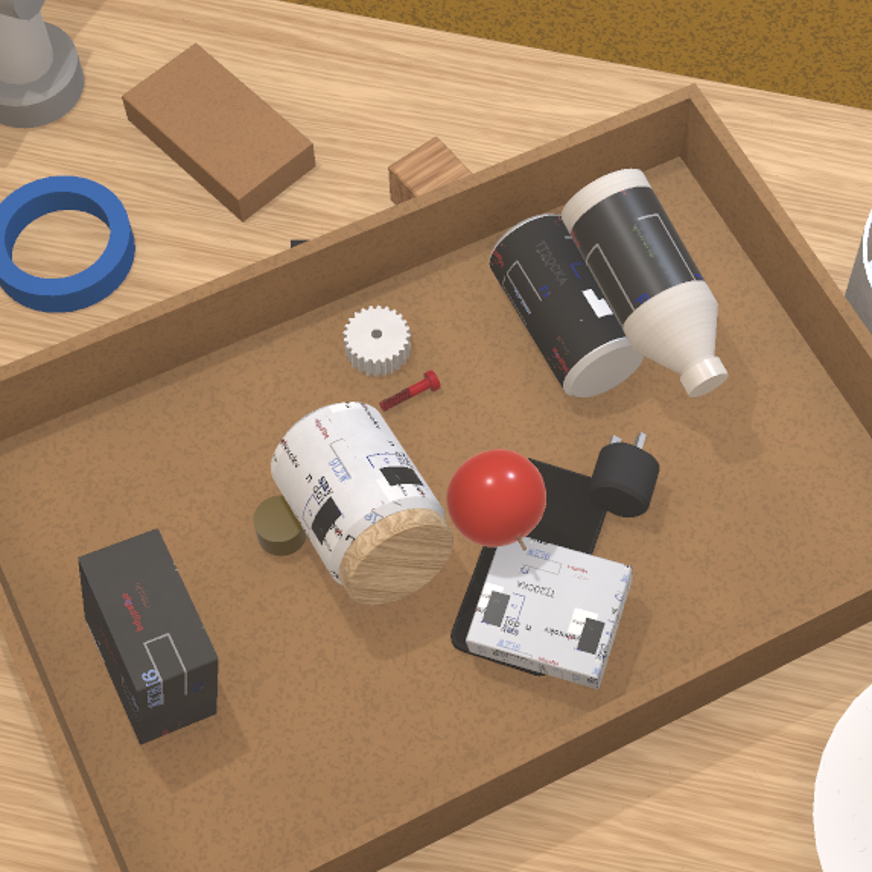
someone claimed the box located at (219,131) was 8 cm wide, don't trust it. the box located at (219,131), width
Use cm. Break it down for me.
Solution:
Distance ≈ 135.5 cm
Edges: (185, 168), (254, 91)
Size in pixels = √((254 − 185)² + (168 − 91)²) = 103 px
Focal length ≈ 1800 px
Actual size = distance × size in pixels ÷ focal length = 135.5 × 103 ÷ 1800 = 7.8 cm
